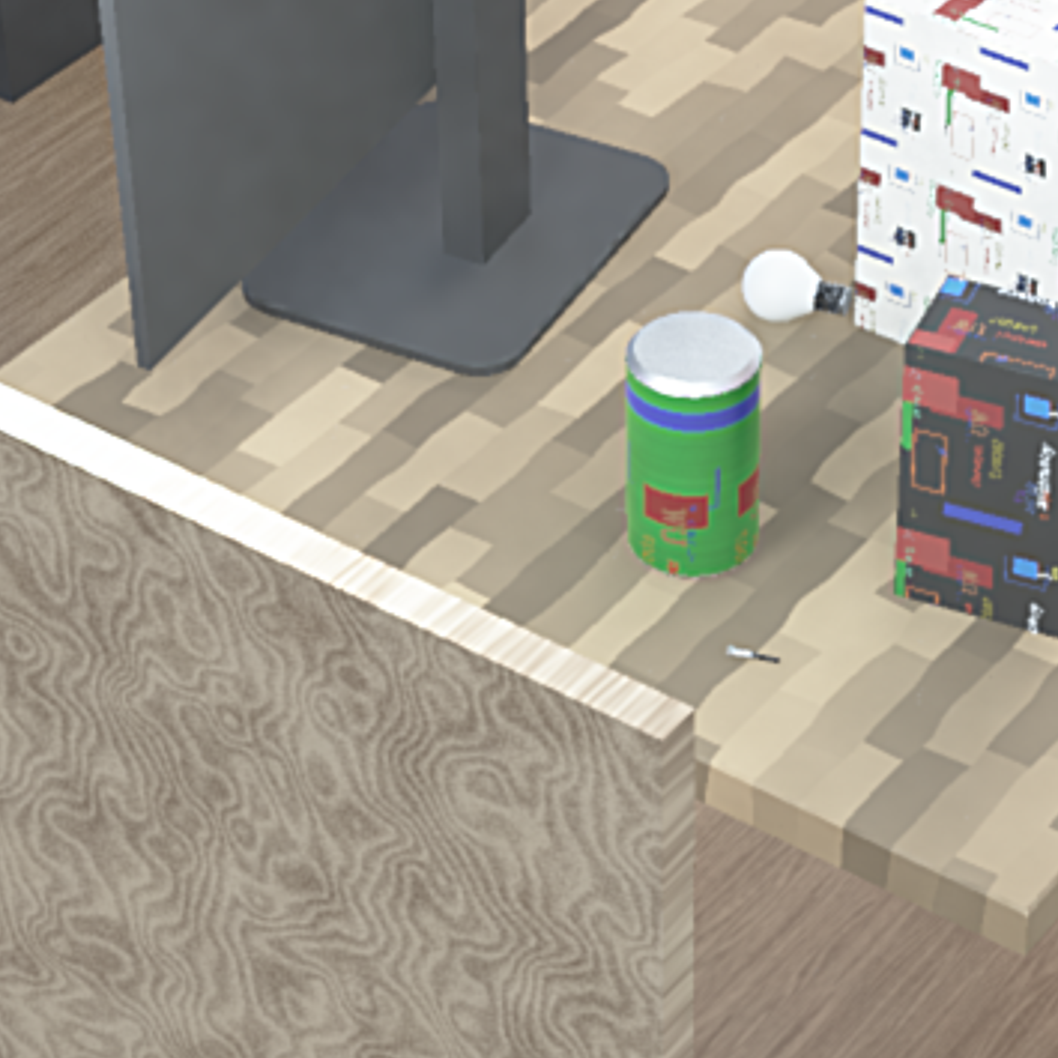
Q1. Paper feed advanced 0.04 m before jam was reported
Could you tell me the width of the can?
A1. About 0.06 m.

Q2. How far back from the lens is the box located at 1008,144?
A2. About 2.01 m.

